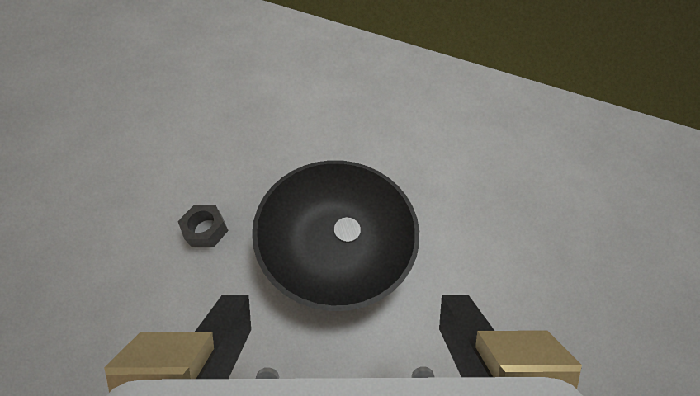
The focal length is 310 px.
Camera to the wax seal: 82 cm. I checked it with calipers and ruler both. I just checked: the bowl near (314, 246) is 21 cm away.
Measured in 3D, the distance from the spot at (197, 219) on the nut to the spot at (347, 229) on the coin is 10 cm.
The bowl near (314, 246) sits 21 cm from the camera.
